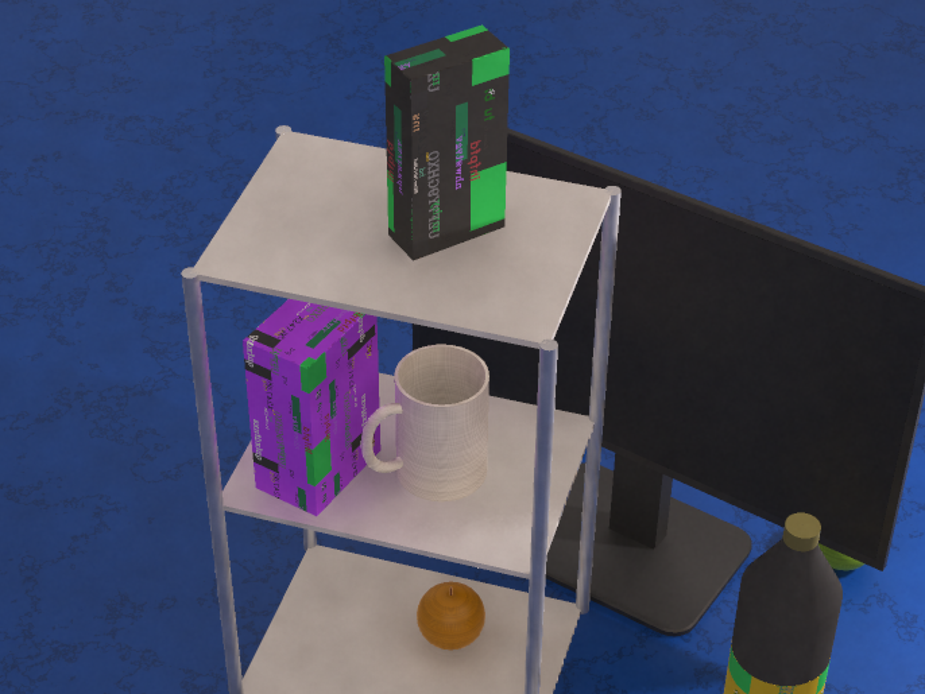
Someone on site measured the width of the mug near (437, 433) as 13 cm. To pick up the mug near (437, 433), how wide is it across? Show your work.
Physical size = 13.0 cm, as given
So the width is 13.0 cm.
